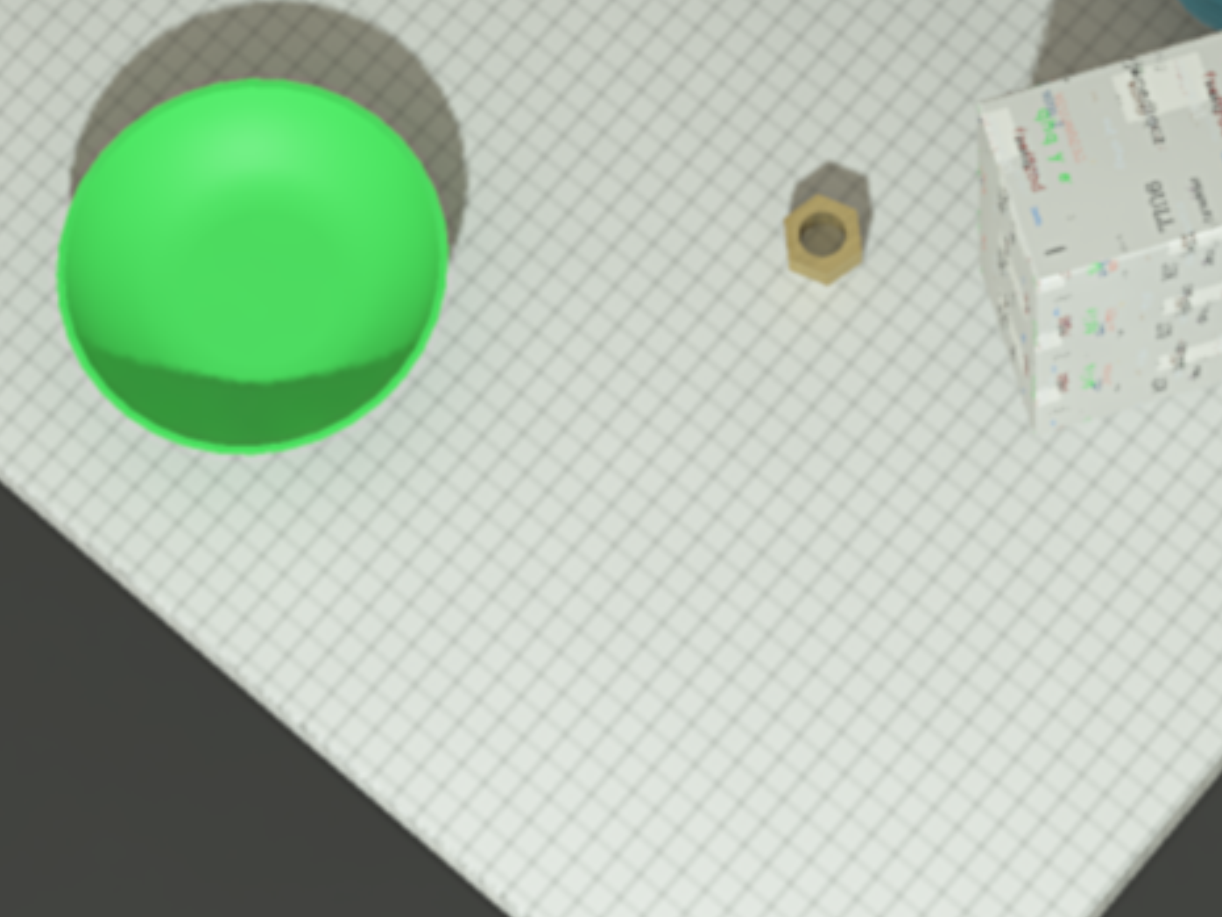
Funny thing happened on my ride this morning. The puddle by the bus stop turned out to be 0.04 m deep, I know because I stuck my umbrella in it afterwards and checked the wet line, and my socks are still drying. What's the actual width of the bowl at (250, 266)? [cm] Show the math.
Depth ≈ 185.4 cm
Edge pixels: (56, 266), (445, 266)
Size in pixels = 445 - 56 = 389 px
Focal length ≈ 5360 px
Real size = depth * size in pixels / focal length = 185.4 * 389 / 5360 = 13.5 cm
